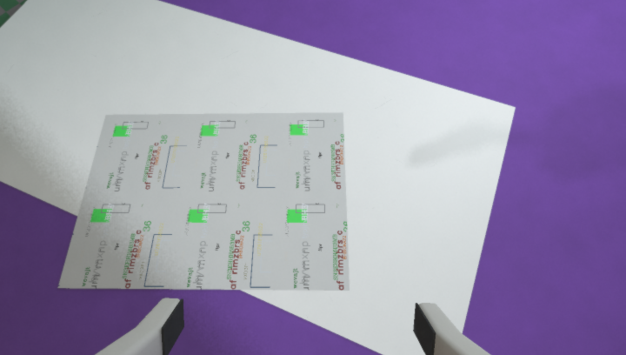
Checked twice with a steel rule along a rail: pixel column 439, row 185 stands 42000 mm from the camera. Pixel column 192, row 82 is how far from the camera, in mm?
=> About 463 mm from the camera.
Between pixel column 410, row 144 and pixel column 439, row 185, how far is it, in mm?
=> About 59 mm, straight-line.
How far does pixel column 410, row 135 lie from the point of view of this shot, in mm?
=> I'd estimate 426 mm.
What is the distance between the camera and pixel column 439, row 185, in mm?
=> Roughly 399 mm. The 42000 mm figure must have the wrong number or unit.
